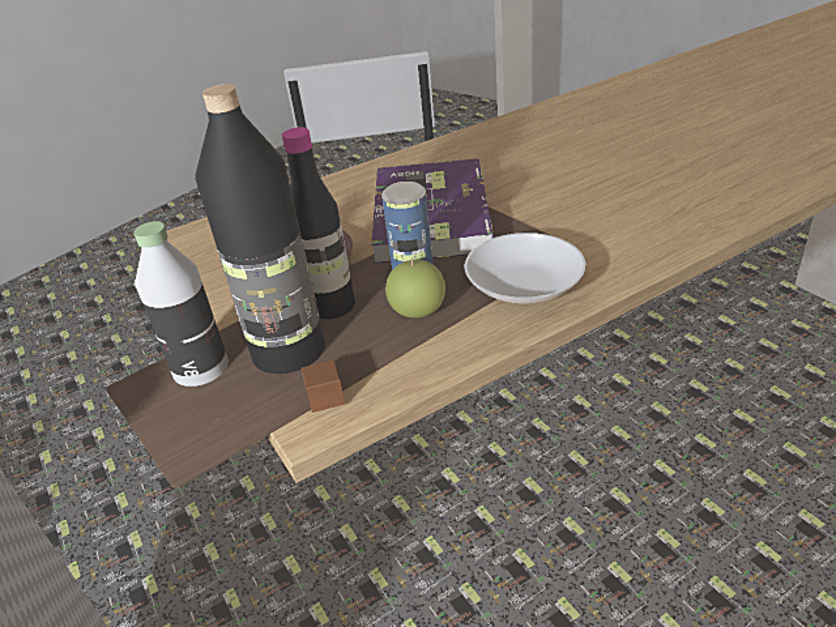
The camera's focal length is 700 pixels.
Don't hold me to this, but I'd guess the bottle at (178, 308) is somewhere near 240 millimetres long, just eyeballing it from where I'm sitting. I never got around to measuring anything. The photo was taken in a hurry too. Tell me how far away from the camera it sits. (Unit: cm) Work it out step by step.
Real size ≈ 19.2 cm
Edge pixels: (145, 223), (208, 382)
Apparent size = √((208 - 145)² + (382 - 223)²) = 171 px
Distance from the camera = focal length × real size / apparent size = 700 × 19.2 / 171 = 78.6 cm
